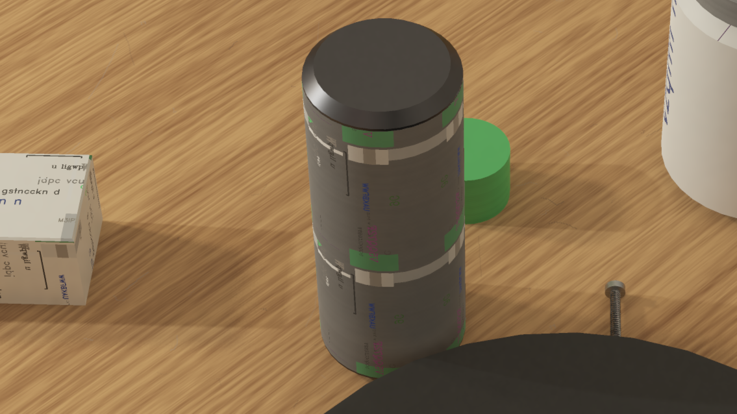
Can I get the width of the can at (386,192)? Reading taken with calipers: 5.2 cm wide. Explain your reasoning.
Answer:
Actual span = 5.2 cm (given)
So the width is 5.2 cm.
